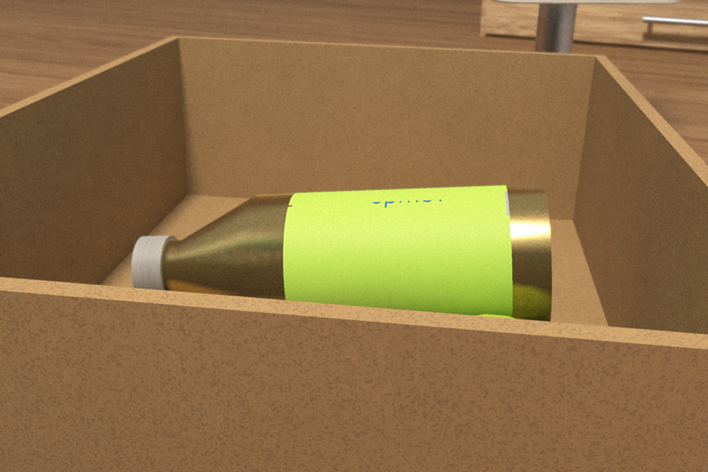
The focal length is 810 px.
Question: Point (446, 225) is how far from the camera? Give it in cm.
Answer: 31.8 centimeters

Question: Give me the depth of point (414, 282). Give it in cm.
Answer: 31.7 centimeters

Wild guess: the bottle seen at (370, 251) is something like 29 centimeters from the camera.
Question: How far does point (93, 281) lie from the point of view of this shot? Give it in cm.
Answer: 45.7 centimeters

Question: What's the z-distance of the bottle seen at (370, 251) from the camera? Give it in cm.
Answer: 31.9 centimeters

